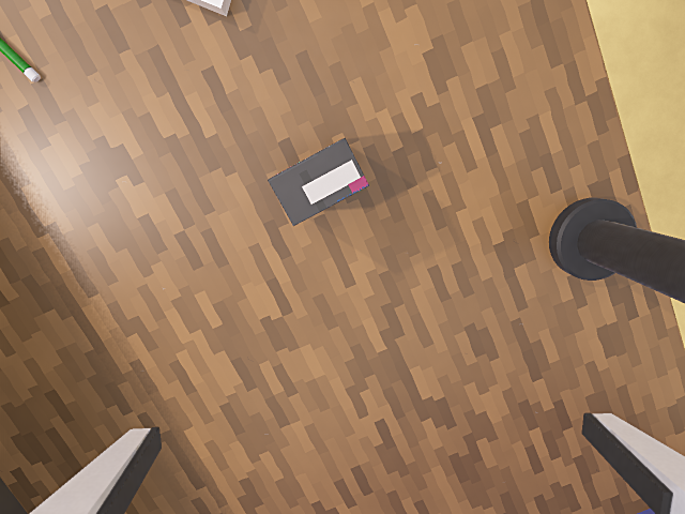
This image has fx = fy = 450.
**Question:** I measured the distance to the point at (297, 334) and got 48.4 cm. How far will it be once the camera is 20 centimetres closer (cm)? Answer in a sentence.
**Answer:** That would be 28.4 centimetres.

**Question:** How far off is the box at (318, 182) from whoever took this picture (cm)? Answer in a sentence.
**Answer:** The depth of the box at (318, 182) is 36.4 centimetres.

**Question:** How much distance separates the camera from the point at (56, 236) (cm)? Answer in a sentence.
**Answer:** The distance from the camera to the point at (56, 236) is 44.7 centimetres.

